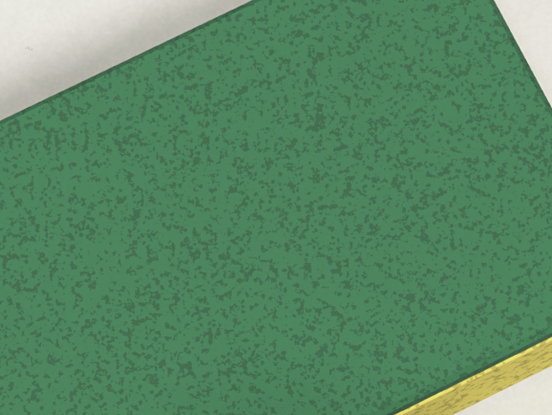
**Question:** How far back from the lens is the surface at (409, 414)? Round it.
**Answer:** 59 cm.

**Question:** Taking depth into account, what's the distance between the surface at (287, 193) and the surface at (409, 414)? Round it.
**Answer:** 4 cm.

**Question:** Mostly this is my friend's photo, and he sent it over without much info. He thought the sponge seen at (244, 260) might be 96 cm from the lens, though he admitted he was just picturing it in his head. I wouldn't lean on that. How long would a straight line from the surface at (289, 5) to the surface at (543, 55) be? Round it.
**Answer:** 6 cm.

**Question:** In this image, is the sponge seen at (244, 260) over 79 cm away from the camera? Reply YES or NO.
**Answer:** NO.

